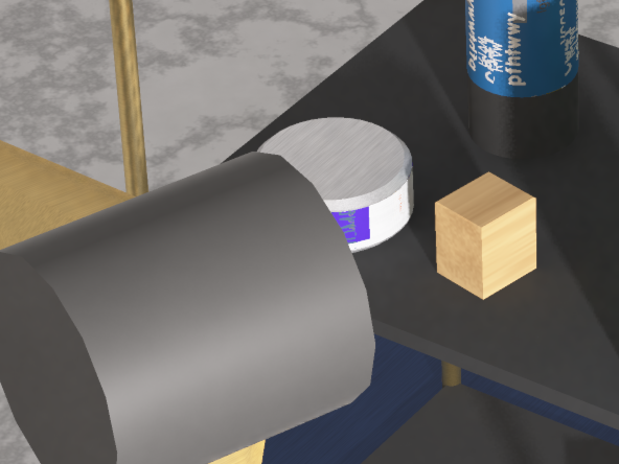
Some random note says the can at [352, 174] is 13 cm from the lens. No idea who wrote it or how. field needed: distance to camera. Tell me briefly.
It's about 206 cm away.
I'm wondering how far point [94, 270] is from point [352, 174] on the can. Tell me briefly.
Somewhere around 55 cm.
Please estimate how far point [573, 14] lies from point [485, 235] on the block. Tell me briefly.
Roughly 16 cm in a straight line.
